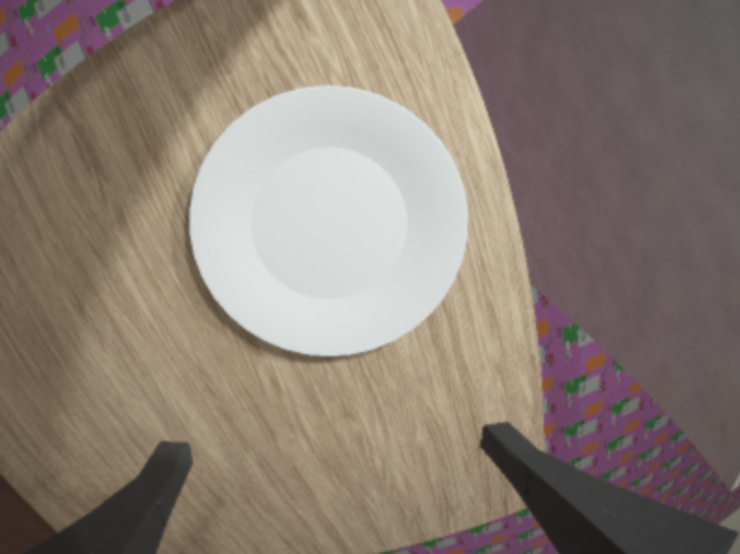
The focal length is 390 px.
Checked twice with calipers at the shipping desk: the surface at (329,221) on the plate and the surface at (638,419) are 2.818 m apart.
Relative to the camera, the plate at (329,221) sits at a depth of 0.489 m.
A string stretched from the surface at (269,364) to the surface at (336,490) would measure 0.306 m.
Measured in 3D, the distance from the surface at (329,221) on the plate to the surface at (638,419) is 2.818 m.
